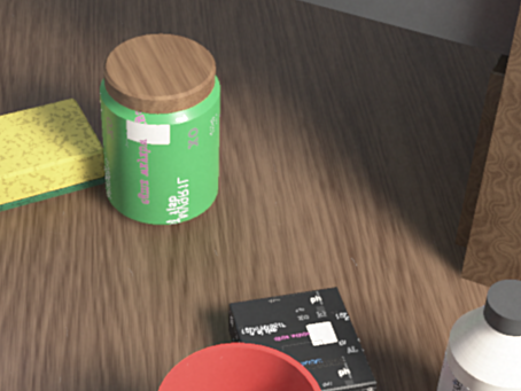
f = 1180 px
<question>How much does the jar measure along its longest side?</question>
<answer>It's 13.3 centimeters long.</answer>
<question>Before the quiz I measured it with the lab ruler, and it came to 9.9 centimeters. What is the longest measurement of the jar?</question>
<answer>No need to estimate: it's 9.9 centimeters.</answer>
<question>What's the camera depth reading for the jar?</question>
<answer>The depth is 58.4 centimeters.</answer>
